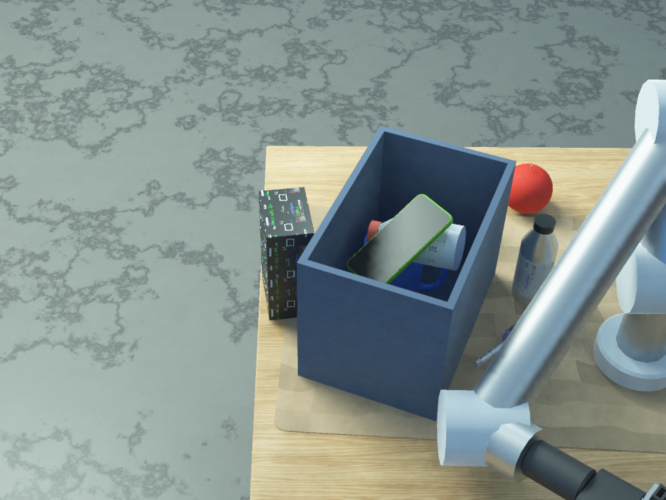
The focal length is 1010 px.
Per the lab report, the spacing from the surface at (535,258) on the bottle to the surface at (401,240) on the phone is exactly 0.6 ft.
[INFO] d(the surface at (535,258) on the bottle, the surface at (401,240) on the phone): 0.6 ft
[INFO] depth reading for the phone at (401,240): 3.7 ft
